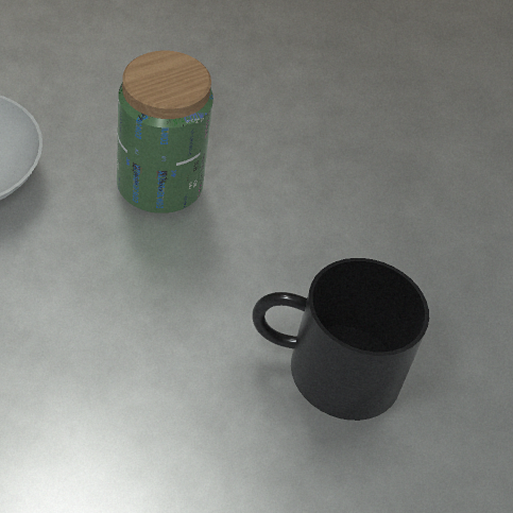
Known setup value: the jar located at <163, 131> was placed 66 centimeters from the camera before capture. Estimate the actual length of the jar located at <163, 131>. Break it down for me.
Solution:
Distance from the camera = 66.0 cm (from the question)
Opposite edges: (163, 213), (166, 51)
Size in the image = √((166 - 163)² + (213 - 51)²) = 162 px
Focal length ≈ 960 px
Actual size = distance from the camera · size in the image / focal length = 66.0 · 162 / 960 = 11.1 cm
